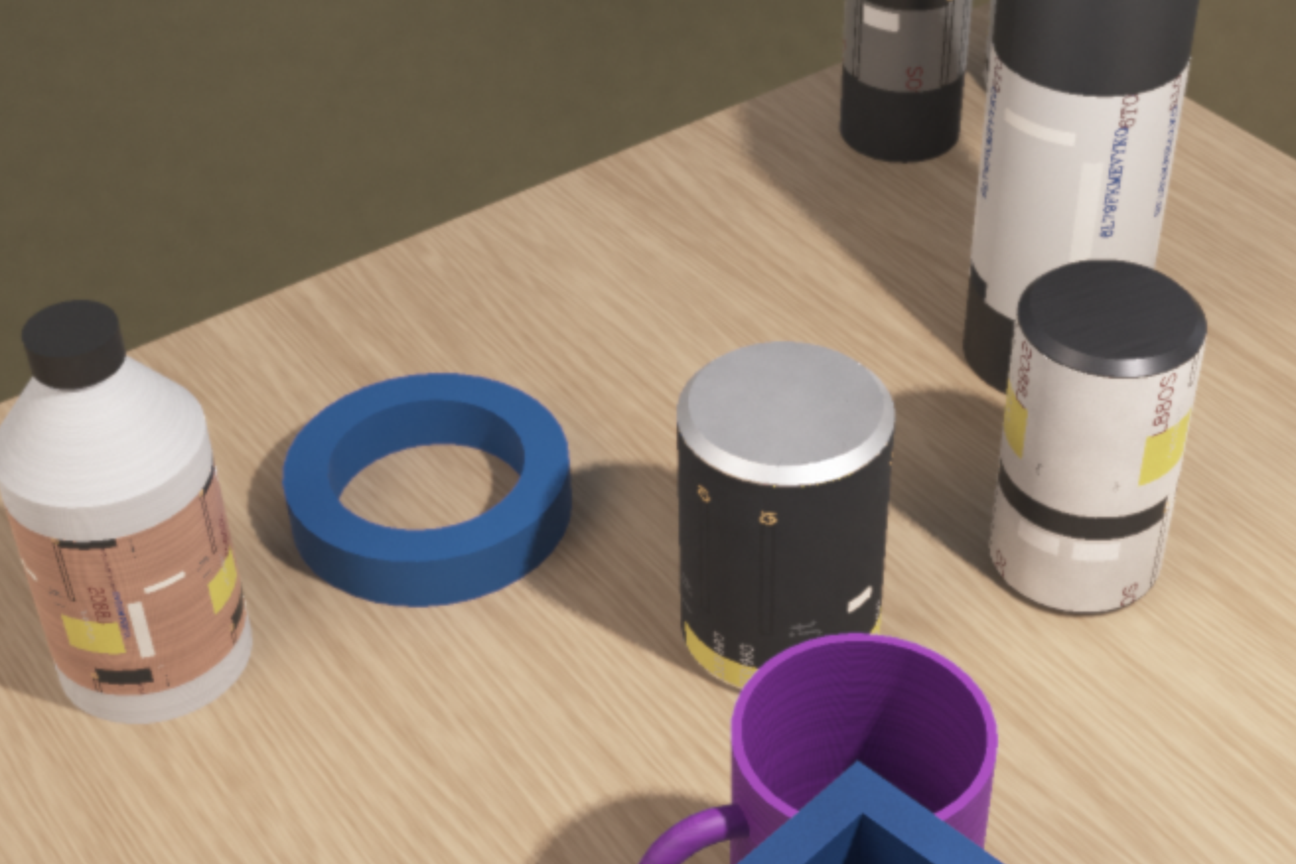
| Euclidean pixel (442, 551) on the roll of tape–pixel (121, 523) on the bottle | 13.1 cm |
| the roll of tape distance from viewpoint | 76.2 cm |
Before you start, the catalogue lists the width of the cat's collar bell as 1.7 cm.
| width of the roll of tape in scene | 10.7 cm |
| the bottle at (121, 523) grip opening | 6.7 cm |
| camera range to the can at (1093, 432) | 71.1 cm |
